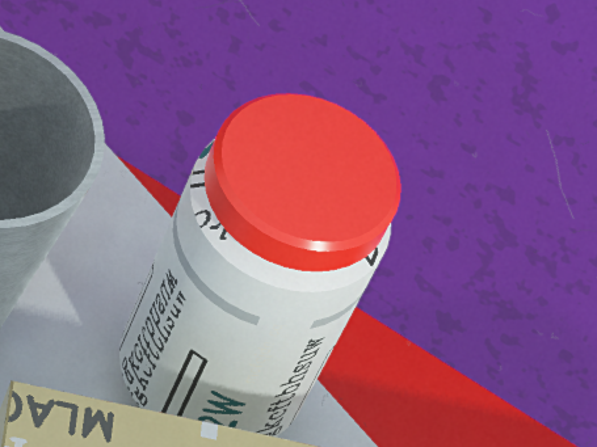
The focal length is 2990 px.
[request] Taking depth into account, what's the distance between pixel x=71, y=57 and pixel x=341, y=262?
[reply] About 22 inches
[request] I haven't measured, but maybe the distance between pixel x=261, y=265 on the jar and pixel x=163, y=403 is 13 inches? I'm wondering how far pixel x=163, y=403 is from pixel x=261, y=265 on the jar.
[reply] About 3.3 inches
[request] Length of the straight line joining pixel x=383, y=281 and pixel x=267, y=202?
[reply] About 21.4 inches
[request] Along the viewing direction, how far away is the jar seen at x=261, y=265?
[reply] About 35.5 inches
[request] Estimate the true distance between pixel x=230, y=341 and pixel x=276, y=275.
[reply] About 1.4 inches
